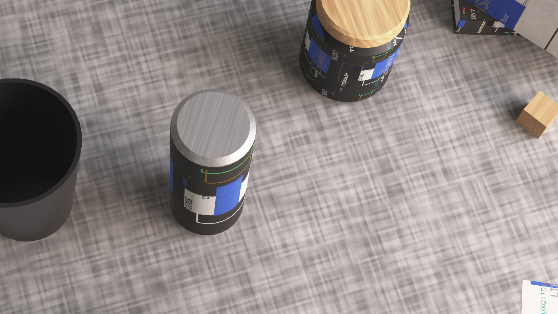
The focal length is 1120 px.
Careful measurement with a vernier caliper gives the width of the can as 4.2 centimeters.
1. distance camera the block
67.9 centimeters from the camera.
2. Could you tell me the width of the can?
4.2 centimeters
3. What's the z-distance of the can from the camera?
It's 55 centimeters away.
